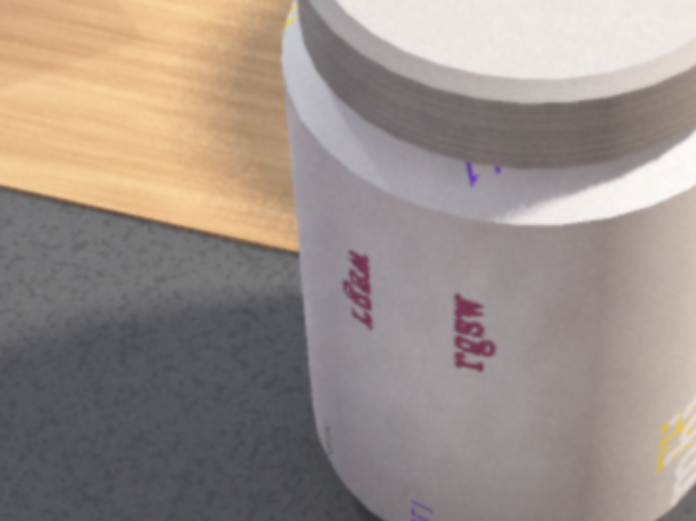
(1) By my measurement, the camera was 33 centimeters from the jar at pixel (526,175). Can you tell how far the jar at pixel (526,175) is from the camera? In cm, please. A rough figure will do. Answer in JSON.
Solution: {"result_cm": 33}
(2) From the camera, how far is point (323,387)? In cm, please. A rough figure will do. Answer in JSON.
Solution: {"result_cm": 40}
